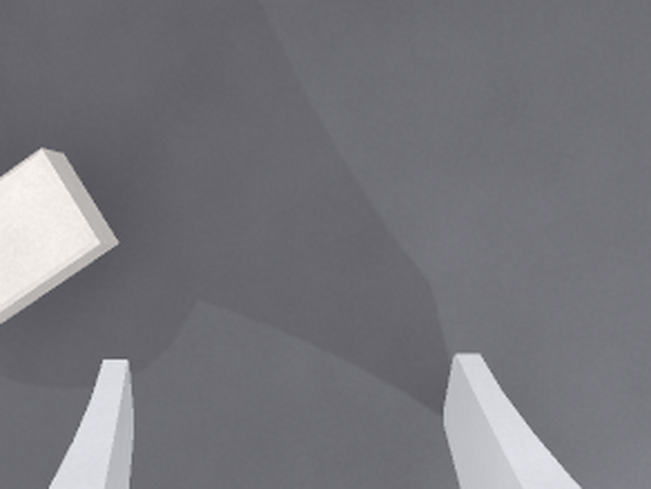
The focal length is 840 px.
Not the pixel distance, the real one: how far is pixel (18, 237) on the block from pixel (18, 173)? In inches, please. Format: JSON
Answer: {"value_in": 0.5}
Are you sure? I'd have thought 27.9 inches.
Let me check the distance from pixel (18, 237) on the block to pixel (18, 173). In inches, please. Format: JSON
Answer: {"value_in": 0.5}
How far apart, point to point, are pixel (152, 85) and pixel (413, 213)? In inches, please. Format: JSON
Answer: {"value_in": 2.2}
